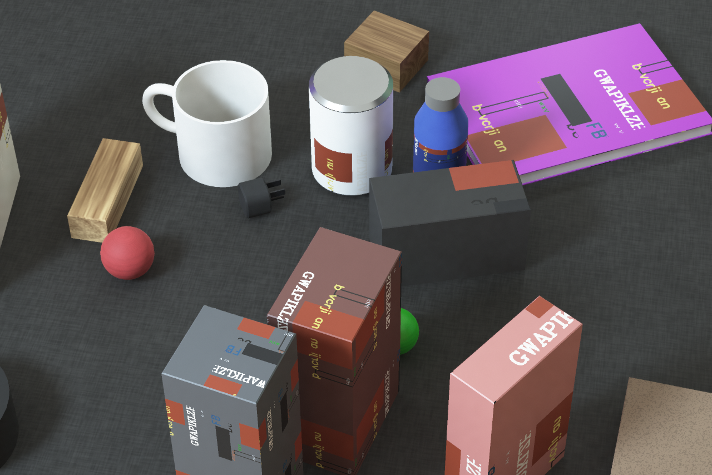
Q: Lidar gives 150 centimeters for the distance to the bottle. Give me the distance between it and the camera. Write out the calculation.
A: Depth = 150.0 cm (from the question)
So the depth is 150.0 cm.
